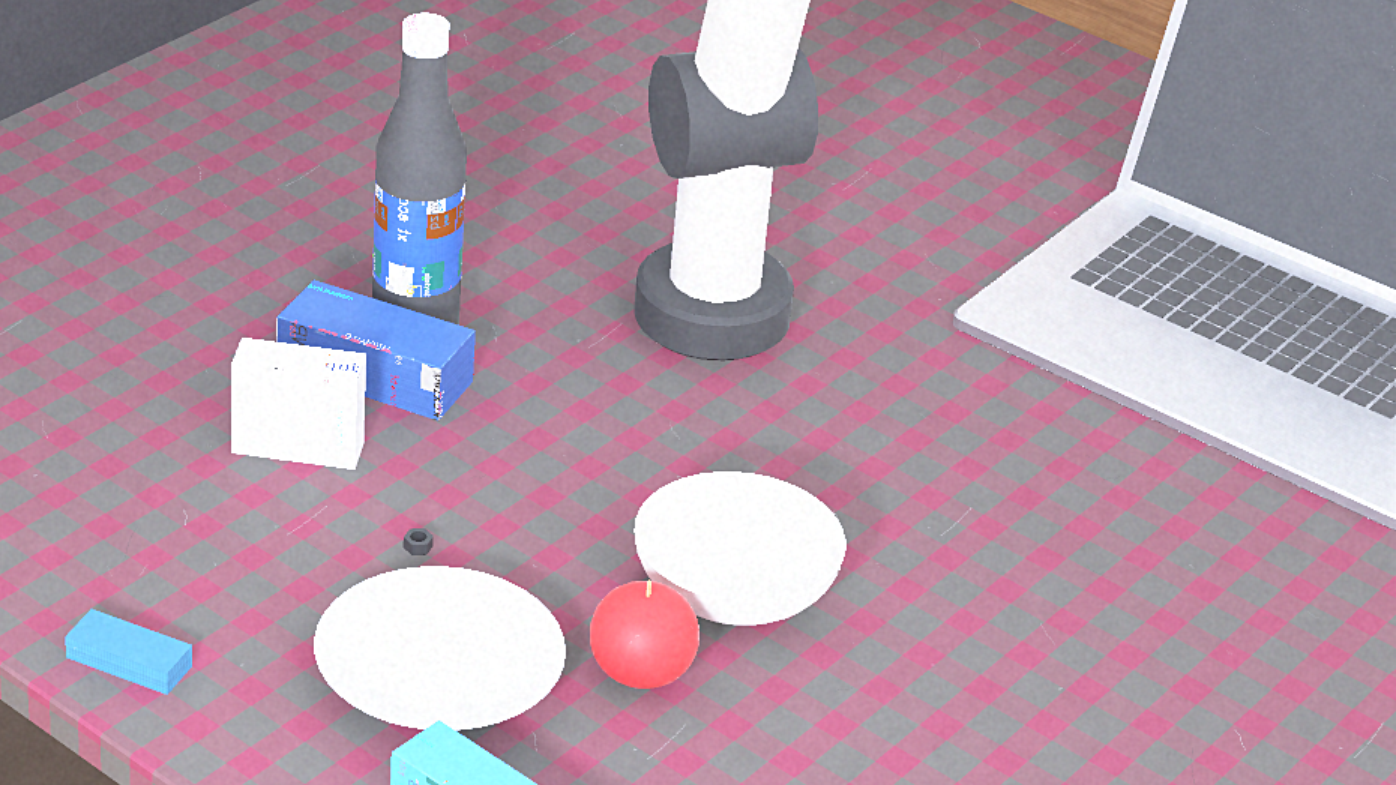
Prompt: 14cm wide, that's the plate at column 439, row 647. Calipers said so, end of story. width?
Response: The true width of the plate at column 439, row 647 is 14cm.

